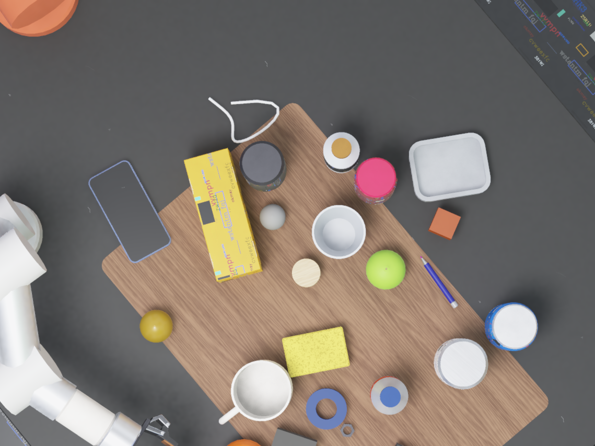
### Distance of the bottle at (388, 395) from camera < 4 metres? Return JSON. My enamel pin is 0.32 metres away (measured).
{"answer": true}

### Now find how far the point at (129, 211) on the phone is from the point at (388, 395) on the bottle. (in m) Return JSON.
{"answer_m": 0.5}

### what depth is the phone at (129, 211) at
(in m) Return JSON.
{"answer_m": 2.73}

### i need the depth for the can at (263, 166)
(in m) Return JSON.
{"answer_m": 2.62}

